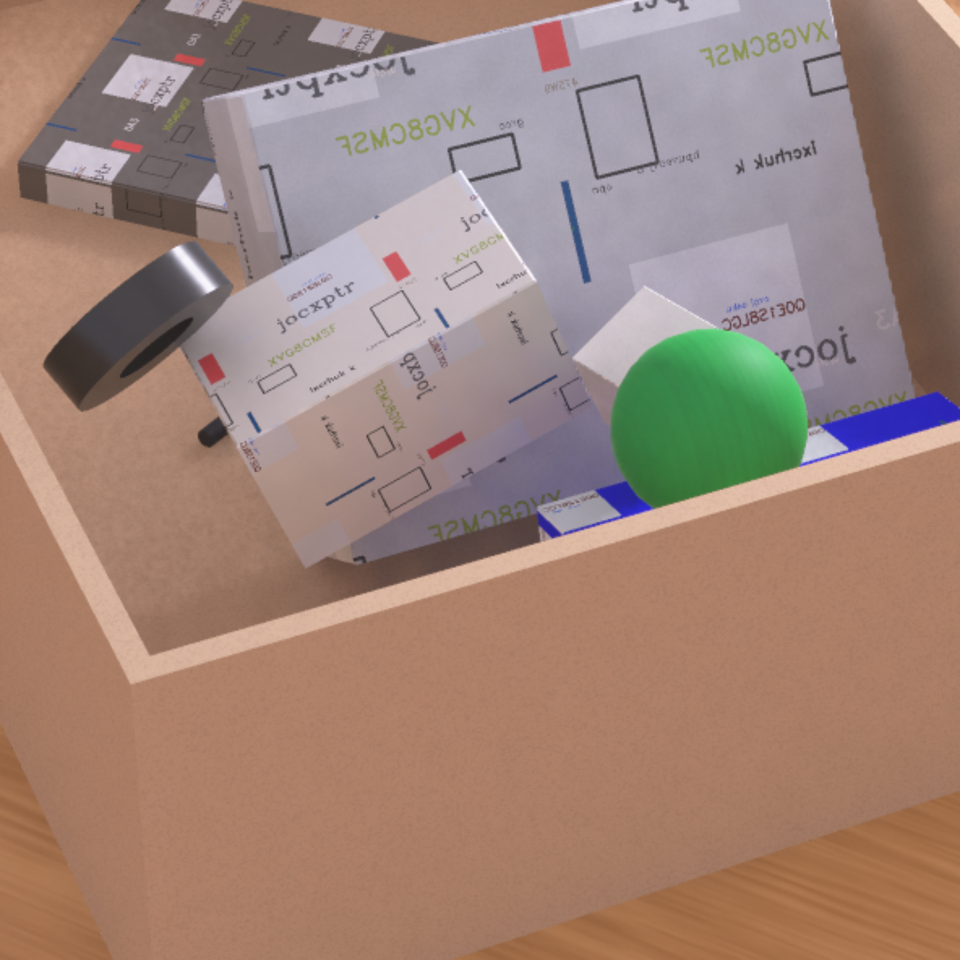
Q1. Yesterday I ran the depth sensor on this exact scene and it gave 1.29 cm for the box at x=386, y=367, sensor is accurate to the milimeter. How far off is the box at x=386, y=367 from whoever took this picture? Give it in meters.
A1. I think there's been a mix-up: it looks like 1.29 metres, not 1.29 cm.

